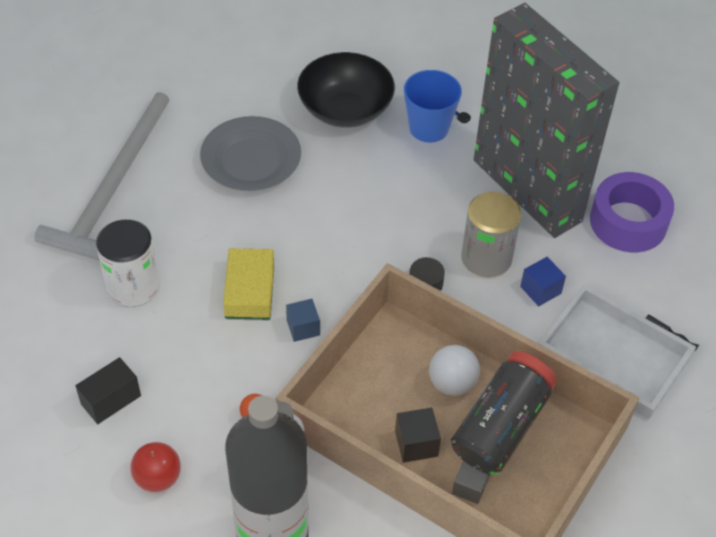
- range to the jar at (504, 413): 1.49 m.
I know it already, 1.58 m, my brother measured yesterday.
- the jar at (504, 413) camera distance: 1.58 m.
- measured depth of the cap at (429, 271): 1.83 m.
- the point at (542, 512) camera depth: 1.63 m.
